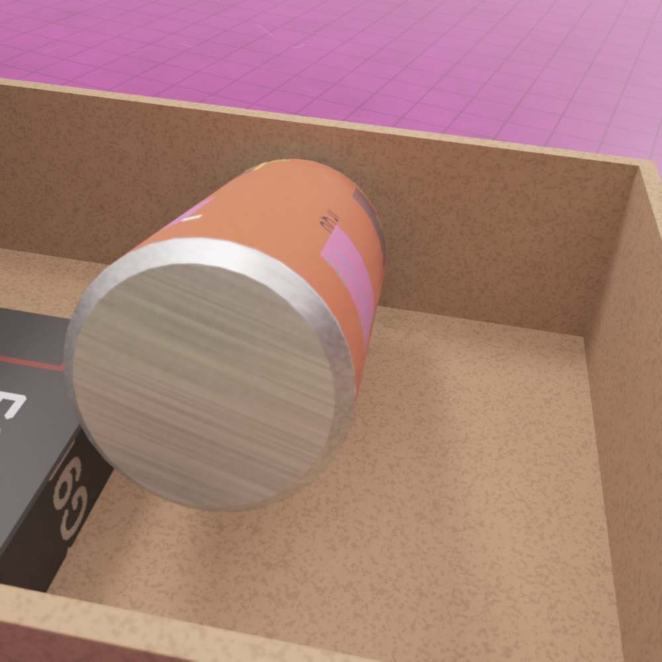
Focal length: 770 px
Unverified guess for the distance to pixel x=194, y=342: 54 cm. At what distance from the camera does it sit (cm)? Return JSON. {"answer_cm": 16.3}
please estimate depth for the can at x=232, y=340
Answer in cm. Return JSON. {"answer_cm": 16.2}
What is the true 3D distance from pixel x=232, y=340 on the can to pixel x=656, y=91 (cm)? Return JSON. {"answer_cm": 47}
